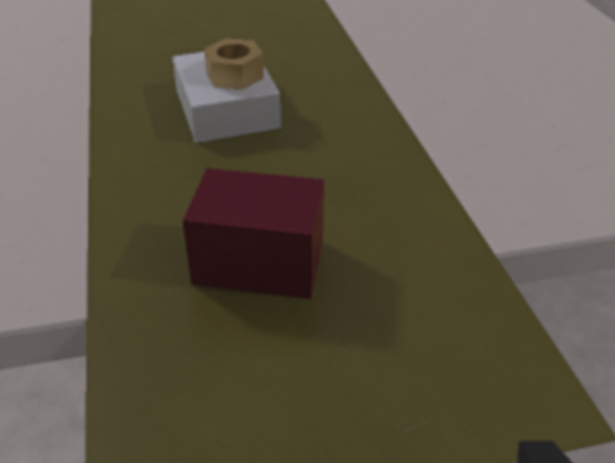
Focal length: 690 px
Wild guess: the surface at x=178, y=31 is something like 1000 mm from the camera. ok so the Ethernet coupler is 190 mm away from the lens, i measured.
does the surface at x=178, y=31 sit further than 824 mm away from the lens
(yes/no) no
